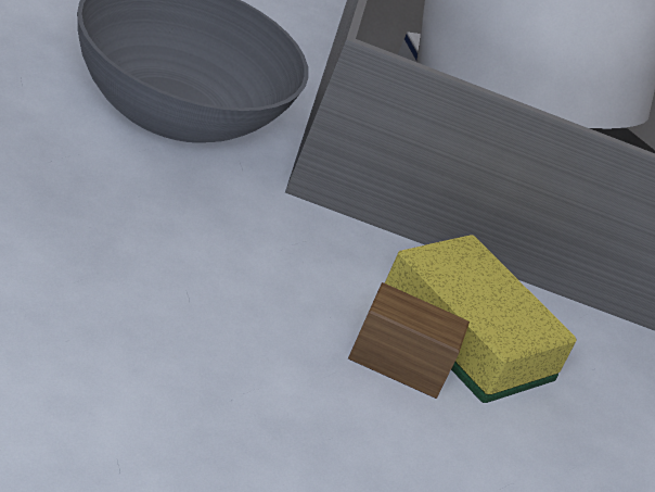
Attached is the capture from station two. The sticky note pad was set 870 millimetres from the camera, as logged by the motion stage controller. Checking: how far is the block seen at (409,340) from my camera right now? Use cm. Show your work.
Real size ≈ 5.6 cm
Endpoints: (364, 320), (454, 360)
Size in the image = √((454 − 364)² + (360 − 320)²) = 98 px
Focal length ≈ 1750 px
Depth = focal length × real size / size in the image = 1750 × 5.6 / 98 = 100.0 cm
